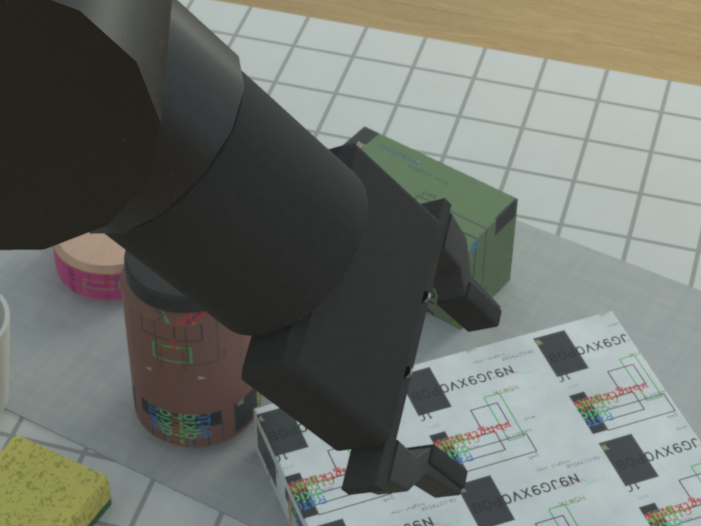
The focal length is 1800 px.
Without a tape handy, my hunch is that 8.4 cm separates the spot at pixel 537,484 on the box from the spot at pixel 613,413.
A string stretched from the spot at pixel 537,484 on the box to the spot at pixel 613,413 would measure 8 cm.
